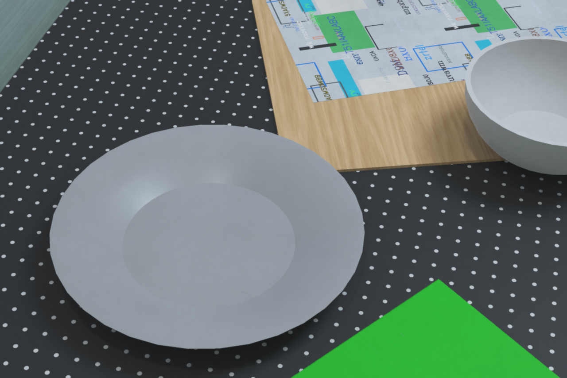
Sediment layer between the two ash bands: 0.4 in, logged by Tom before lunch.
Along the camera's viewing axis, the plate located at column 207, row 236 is 19.7 in out.
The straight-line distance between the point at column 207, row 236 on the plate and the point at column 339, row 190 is 2.9 in.
